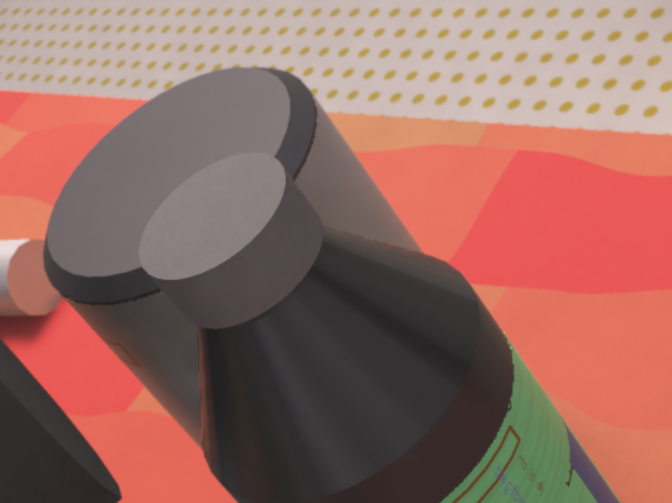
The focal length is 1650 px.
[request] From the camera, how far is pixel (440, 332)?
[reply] Somewhere near 293mm.
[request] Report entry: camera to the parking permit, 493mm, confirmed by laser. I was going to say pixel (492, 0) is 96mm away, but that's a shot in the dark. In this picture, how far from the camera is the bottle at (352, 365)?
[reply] Approximately 285mm.
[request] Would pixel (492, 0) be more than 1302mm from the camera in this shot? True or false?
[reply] True.
